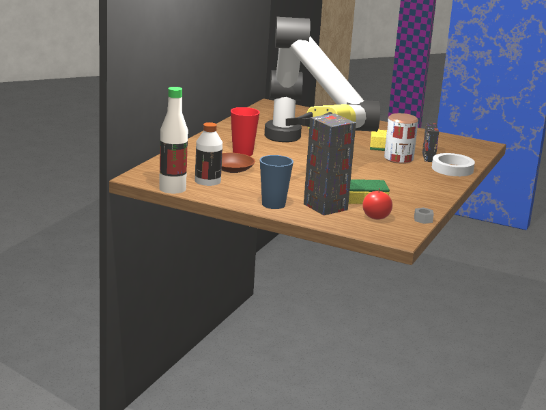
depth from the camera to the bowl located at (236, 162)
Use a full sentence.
The distance between the lens and the bowl located at (236, 162) is 2.49 m.
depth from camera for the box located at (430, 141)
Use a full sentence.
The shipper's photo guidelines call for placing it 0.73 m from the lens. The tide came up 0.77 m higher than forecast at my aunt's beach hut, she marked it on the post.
Along the camera's viewing axis, the box located at (430, 141) is 2.58 m out.
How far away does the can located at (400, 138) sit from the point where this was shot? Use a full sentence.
Seen from the camera, the can located at (400, 138) lies at a depth of 2.55 m.
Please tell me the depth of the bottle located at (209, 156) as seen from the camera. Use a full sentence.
The distance between the lens and the bottle located at (209, 156) is 2.33 m.
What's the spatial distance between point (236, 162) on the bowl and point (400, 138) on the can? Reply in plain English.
Straight-line distance, point (236, 162) on the bowl to point (400, 138) on the can: 0.41 m.
